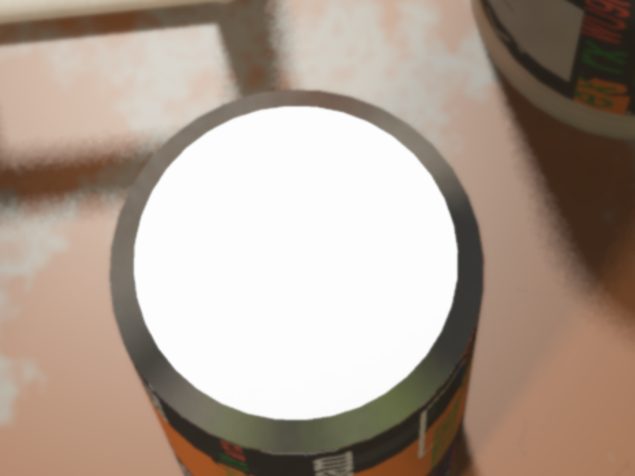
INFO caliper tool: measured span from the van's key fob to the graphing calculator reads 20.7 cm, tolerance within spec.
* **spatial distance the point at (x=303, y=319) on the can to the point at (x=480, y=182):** 14.9 cm
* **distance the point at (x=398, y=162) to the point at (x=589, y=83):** 12.1 cm
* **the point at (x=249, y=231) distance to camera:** 36.8 cm
